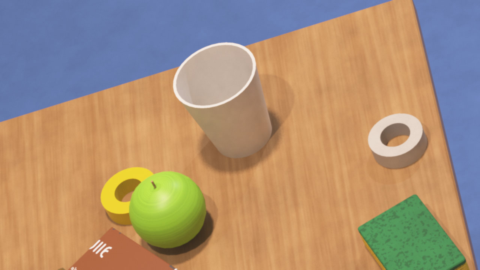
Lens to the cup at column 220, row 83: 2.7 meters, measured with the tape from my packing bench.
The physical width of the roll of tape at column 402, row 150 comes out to 0.07 meters.
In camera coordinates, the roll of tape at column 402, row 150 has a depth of 2.57 meters.
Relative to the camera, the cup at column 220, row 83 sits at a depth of 2.7 meters.
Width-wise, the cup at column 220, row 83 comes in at 0.1 meters.
